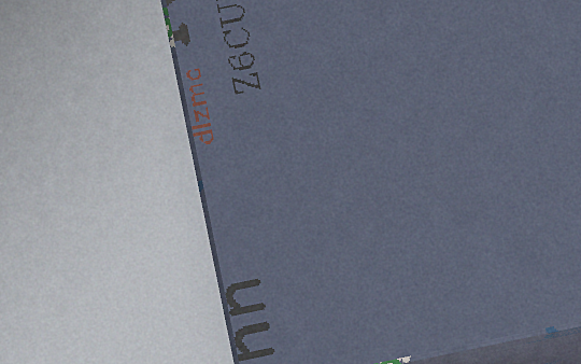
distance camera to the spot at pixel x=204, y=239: 0.602 m
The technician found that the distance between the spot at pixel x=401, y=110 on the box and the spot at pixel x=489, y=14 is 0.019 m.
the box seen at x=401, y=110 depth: 0.42 m
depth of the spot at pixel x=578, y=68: 0.419 m
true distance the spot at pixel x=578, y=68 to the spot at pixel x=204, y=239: 0.185 m
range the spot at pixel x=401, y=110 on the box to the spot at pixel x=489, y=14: 0.019 m
